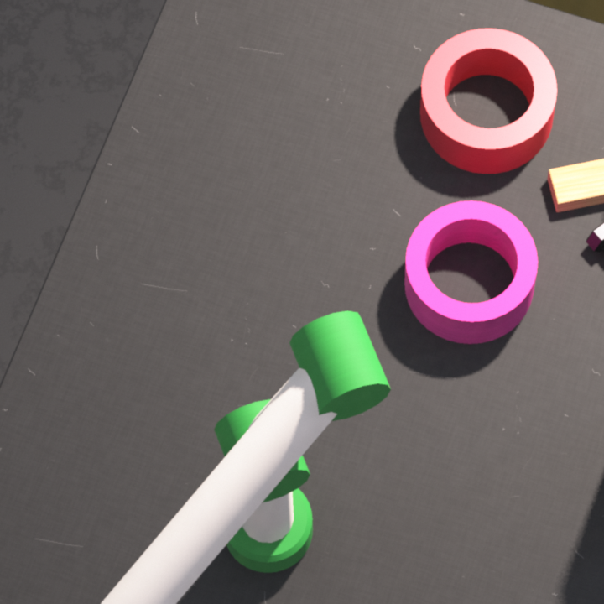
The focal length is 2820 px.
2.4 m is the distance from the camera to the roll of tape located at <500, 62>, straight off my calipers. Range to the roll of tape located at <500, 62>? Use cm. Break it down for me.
Distance = 240.0 cm (from the question)
There's nothing to calculate: the depth is 240.0 cm.
